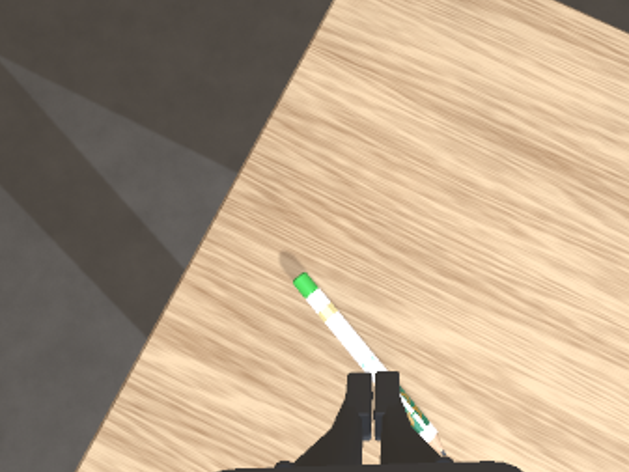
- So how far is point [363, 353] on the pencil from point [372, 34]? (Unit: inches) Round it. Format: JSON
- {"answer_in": 7}
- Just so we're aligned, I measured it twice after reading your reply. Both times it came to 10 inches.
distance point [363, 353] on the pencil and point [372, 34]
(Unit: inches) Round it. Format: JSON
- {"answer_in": 10}
